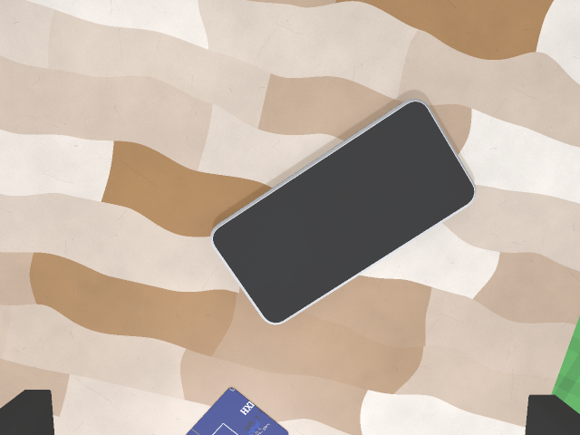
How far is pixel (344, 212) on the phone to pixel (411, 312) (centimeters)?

8.3 centimeters

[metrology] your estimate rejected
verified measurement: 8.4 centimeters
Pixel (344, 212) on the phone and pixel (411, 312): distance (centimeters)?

8.4 centimeters

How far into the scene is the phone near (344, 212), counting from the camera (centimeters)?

29 centimeters

